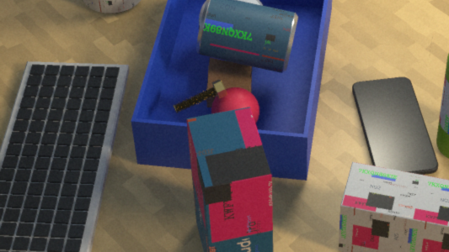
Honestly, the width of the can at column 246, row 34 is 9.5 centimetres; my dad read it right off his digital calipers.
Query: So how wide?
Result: 9.5 centimetres.
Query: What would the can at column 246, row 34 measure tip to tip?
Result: 14.3 centimetres.
